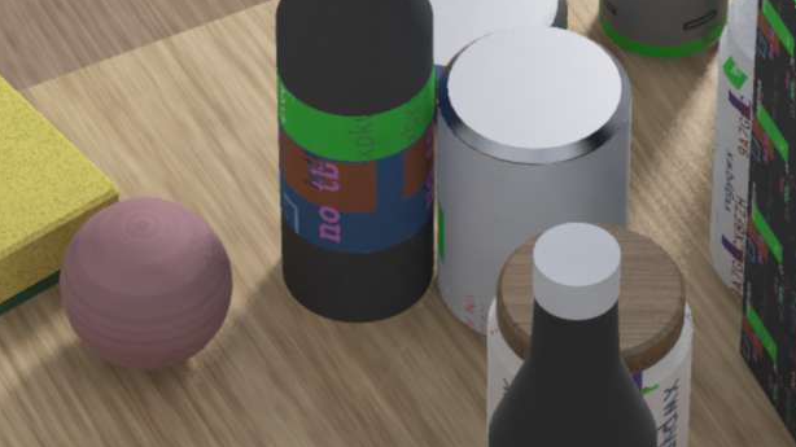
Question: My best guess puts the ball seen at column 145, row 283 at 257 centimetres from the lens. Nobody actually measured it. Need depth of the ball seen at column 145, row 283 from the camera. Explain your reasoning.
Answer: Physical size ≈ 6.6 cm
Opposite edges: (69, 321), (222, 245)
Size in the image = √((222 - 69)² + (321 - 245)²) = 171 px
Focal length ≈ 6090 px
Depth = focal length · physical size / size in the image = 6090 · 6.6 / 171 = 235.1 cm
